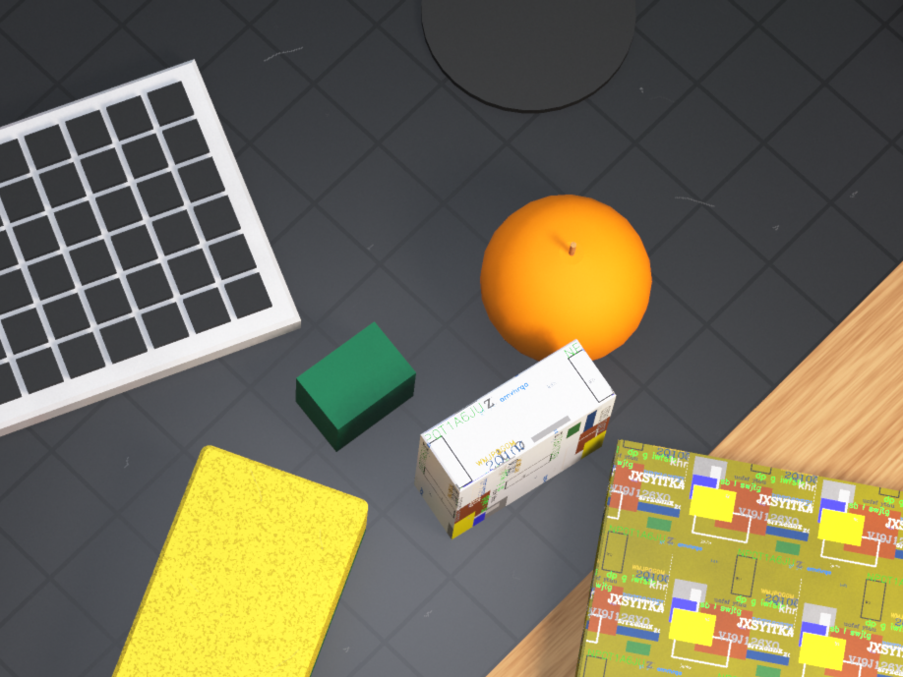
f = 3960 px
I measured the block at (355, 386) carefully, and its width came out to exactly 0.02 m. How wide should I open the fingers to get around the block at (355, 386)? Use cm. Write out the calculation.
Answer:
Real size = 2.0 cm (your figure)
Answer: 2.0 cm
